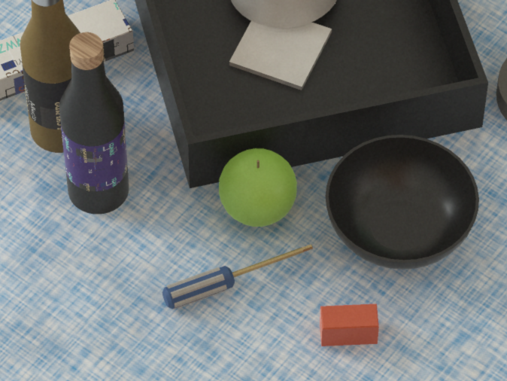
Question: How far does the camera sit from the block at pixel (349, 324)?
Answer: 2.41 meters

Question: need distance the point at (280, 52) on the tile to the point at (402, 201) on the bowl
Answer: 0.21 meters

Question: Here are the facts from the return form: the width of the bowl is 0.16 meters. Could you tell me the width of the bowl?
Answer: 0.16 meters

